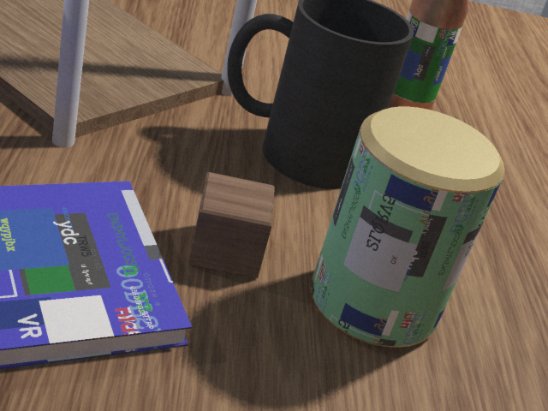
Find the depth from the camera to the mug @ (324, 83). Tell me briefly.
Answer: Close to 53.4 cm.
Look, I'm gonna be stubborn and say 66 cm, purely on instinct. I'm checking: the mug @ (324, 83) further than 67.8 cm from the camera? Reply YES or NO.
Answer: NO.
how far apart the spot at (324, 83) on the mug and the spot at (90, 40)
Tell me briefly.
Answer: It comes to 21.2 cm.
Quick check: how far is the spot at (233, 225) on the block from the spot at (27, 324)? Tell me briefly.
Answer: About 12 cm, straight-line.
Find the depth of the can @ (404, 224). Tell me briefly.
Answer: I'd estimate 41.2 cm.
